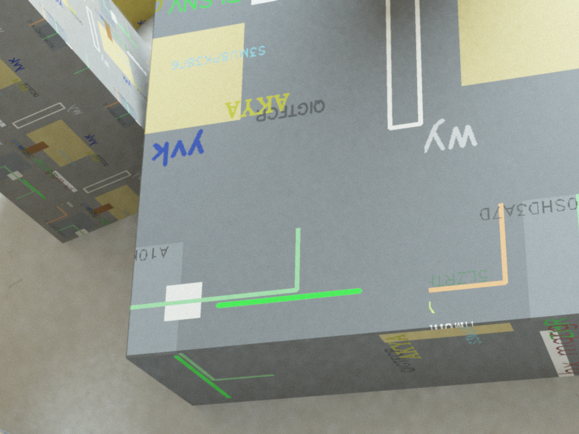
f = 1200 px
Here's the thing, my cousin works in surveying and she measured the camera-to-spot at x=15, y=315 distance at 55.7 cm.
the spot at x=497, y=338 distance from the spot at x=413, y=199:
5.9 cm
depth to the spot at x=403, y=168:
44.7 cm
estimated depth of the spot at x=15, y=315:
55.7 cm
